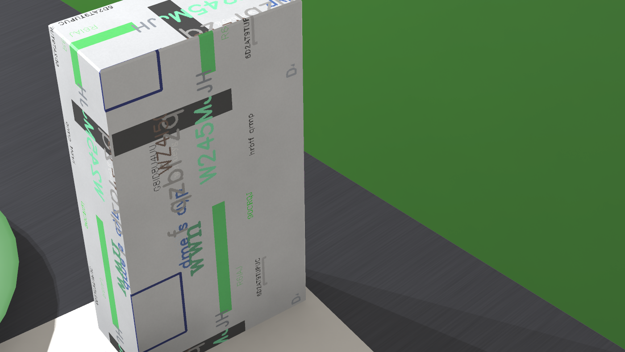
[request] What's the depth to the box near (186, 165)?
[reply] Around 47.7 cm.
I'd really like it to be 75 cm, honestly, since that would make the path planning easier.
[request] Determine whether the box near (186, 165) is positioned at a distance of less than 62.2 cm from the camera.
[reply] Yes.
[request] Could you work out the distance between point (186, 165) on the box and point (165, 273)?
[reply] Around 5.5 cm.
